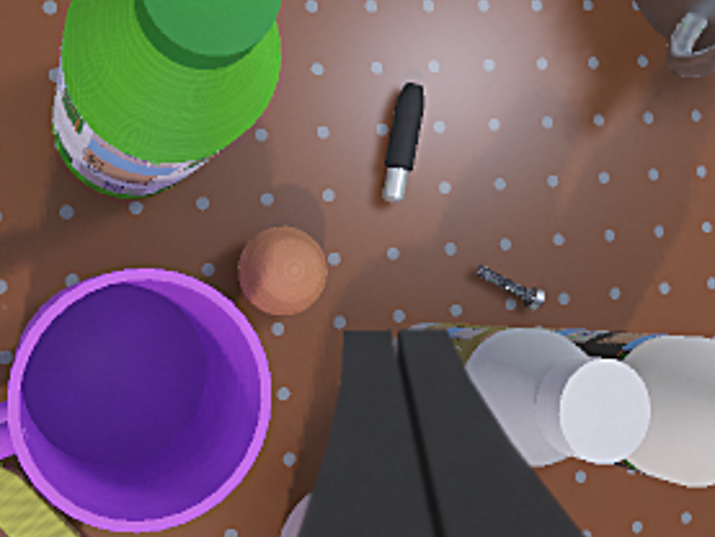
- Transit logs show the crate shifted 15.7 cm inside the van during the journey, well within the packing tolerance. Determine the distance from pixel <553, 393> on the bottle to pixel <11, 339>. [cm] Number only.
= 19.3
